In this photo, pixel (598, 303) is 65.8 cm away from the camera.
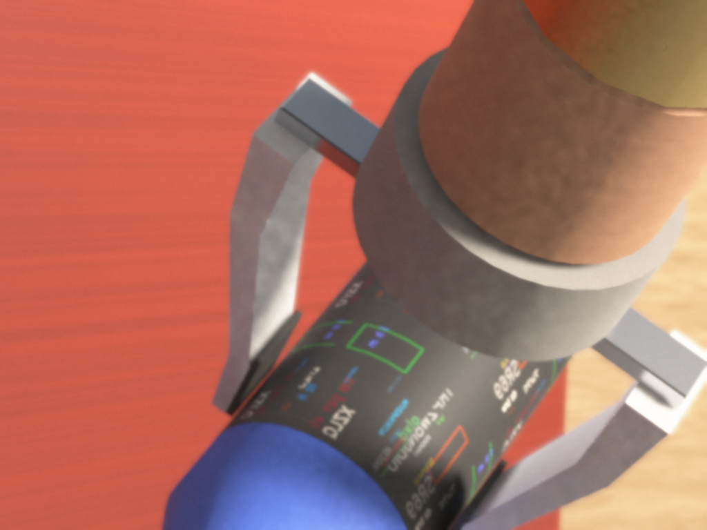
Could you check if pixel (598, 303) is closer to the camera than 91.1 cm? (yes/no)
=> yes
